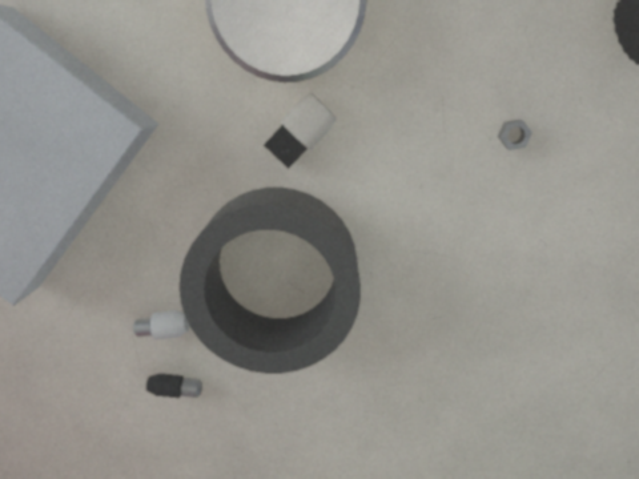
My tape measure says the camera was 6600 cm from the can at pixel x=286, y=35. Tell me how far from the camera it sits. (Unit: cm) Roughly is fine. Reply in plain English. 6600 cm can't be right. It looks like about 30 cm.
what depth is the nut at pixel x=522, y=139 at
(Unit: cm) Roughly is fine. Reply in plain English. 34 cm, roughly.
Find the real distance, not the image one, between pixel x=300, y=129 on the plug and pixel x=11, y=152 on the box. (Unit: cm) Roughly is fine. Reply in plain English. The distance is about 16 cm.
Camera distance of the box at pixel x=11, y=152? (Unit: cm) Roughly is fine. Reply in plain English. I'd estimate 32 cm.
